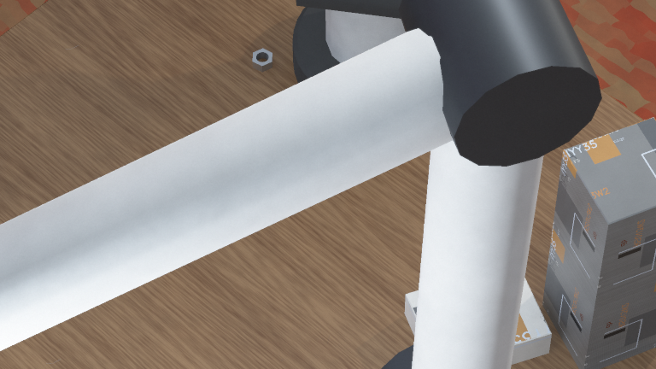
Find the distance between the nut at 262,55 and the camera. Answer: The camera is 191 cm from the nut at 262,55.
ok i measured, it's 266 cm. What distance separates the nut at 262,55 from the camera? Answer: The camera is 266 cm from the nut at 262,55.
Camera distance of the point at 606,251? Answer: It's 223 cm away.
